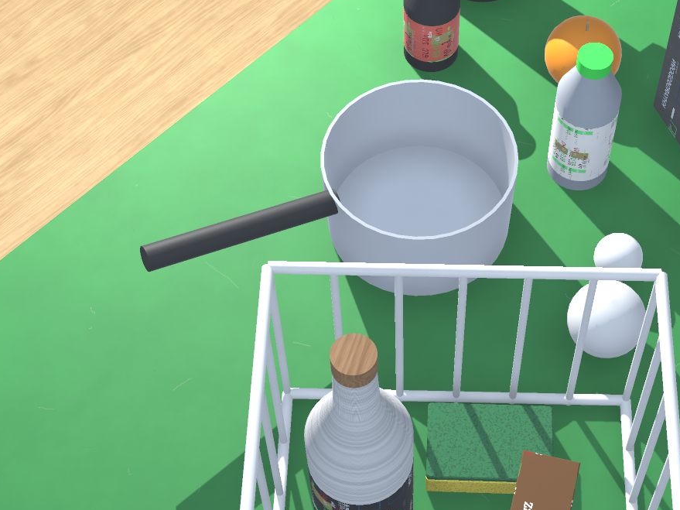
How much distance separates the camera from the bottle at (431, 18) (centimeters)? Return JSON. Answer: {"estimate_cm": 134.3}
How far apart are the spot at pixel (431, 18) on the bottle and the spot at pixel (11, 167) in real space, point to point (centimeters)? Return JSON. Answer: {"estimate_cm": 122.4}
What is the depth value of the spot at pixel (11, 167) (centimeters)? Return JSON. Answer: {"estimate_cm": 239.4}
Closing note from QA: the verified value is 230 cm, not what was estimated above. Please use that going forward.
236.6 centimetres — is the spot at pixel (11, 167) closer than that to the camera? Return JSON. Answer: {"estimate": true}
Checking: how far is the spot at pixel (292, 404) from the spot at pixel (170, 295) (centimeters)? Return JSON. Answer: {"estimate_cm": 15}
